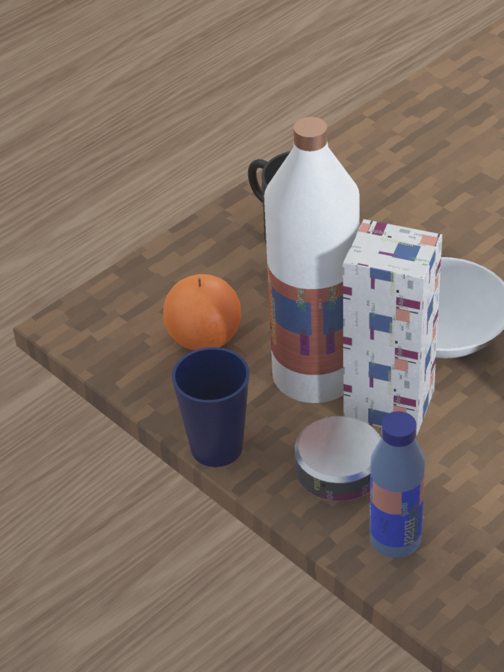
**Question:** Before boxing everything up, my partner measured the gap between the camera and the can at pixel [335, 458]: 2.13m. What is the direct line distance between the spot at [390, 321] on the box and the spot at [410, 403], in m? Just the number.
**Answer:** 0.14

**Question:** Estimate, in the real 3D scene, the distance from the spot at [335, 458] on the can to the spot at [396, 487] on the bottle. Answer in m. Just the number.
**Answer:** 0.17

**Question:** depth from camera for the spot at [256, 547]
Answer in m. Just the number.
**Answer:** 3.37

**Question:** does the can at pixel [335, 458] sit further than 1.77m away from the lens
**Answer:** Yes

